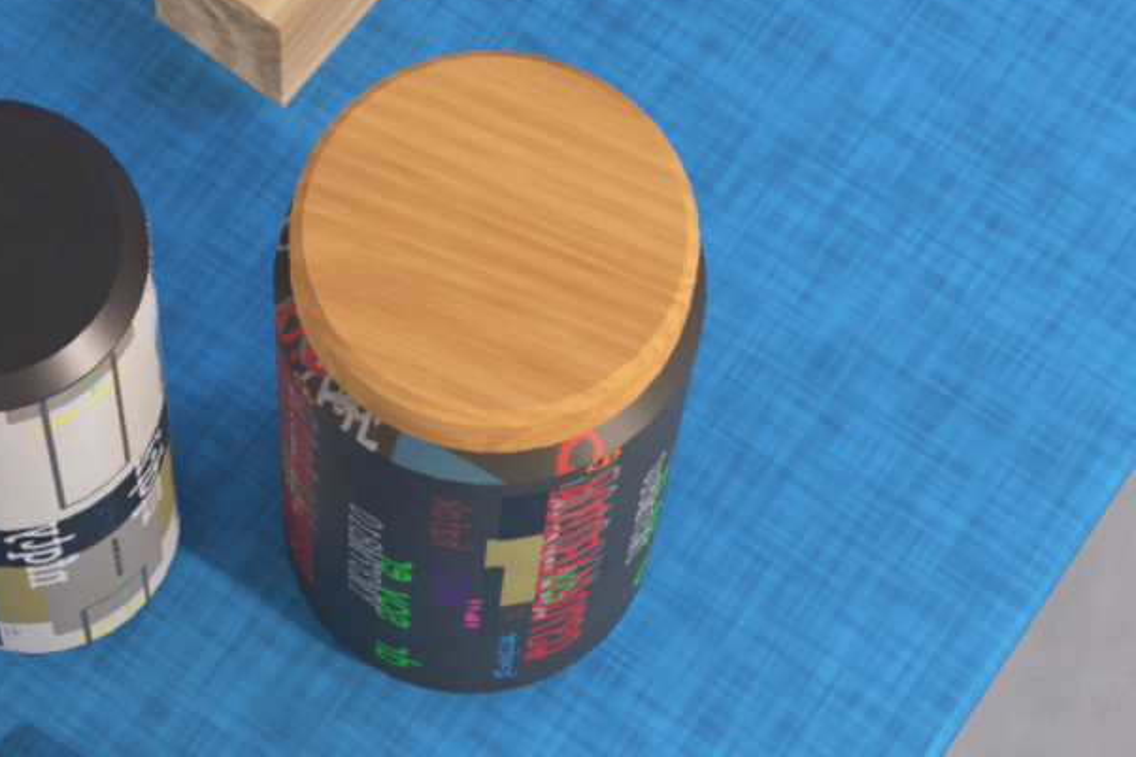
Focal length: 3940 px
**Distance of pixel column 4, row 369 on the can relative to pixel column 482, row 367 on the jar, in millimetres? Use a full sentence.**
Going straight from pixel column 482, row 367 on the jar to pixel column 4, row 369 on the can covers 73 millimetres.

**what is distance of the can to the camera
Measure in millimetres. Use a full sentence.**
The z-distance from the camera to the can is 601 millimetres.

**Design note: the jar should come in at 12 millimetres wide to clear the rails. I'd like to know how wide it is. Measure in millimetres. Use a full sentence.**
The jar has a width of 66 millimetres.

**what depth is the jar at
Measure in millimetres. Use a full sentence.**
Along the camera's viewing axis, the jar is 595 millimetres out.

